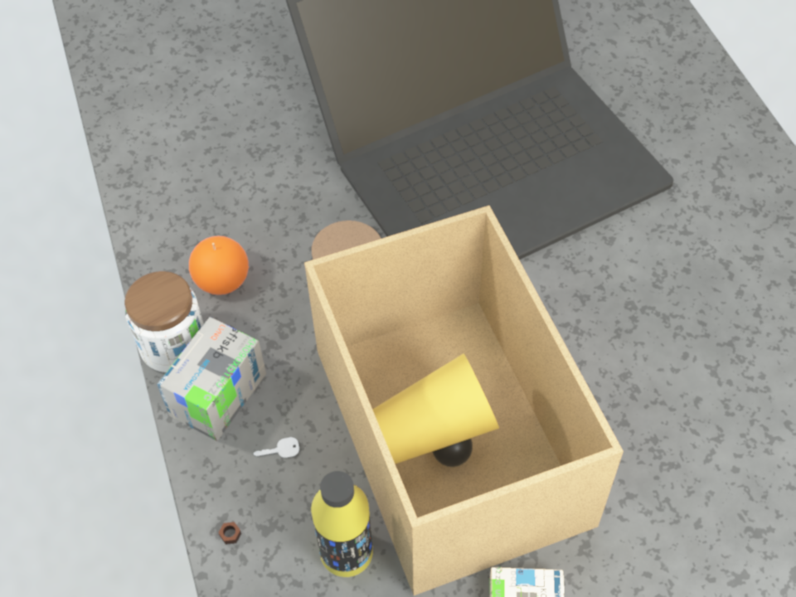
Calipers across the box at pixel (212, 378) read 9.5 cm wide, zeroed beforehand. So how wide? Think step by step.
Real size ~ 9.5 cm (as stated)
No estimate is needed, so the answer is 9.5 cm.
